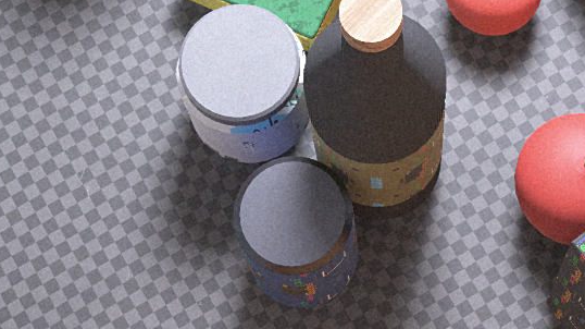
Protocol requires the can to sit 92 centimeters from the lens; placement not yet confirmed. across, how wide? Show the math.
Depth ~ 105.5 cm
Edge pixels: (242, 245), (354, 217)
Size in the image = sqrt((354 - 242)**2 + (245 - 217)**2) = 115 px
Focal length ~ 1930 px
Physical size = depth * size in the image / focal length = 105.5 * 115 / 1930 = 6.3 cm
